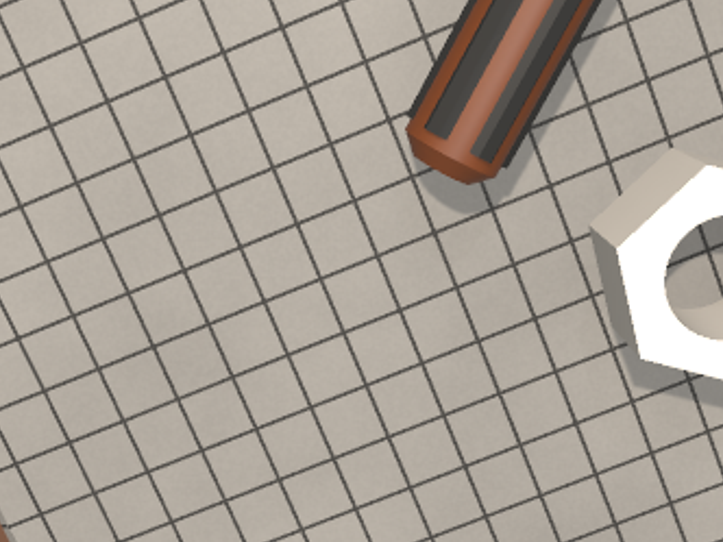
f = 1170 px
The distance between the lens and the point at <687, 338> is 19 cm.
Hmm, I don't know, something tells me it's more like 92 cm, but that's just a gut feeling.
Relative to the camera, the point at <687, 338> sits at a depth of 19 cm.
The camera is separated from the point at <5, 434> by 20 cm.
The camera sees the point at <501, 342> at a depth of 20 cm.
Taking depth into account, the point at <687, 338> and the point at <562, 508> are 4 cm apart.
